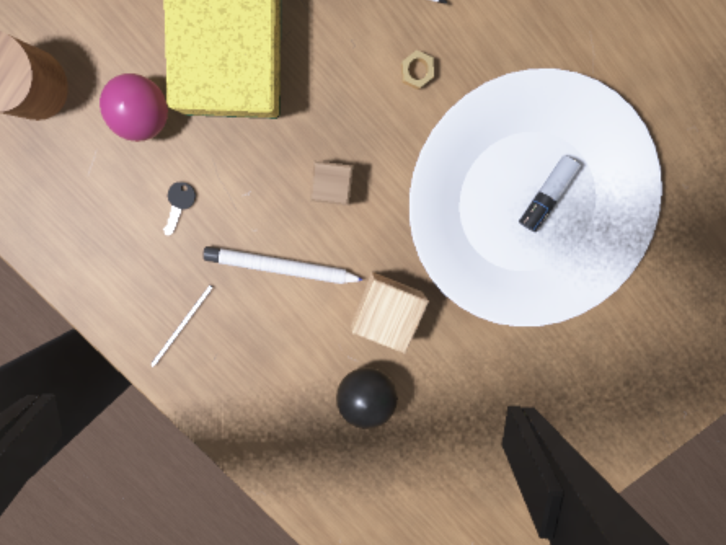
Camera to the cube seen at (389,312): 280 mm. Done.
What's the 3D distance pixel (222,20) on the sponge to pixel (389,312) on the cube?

145 mm

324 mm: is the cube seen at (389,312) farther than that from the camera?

no

